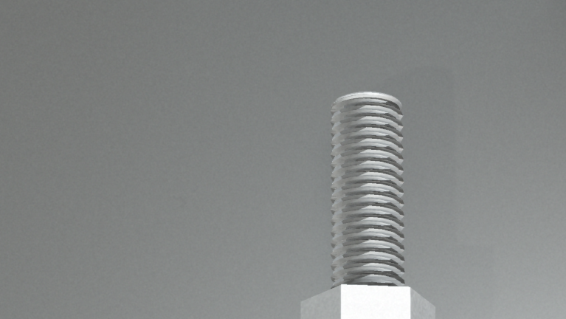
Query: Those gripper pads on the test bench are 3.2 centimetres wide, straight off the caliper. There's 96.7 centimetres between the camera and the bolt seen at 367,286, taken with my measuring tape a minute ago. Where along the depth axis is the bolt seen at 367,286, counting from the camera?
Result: In camera coordinates, the bolt seen at 367,286 has a depth of 96.7 centimetres.
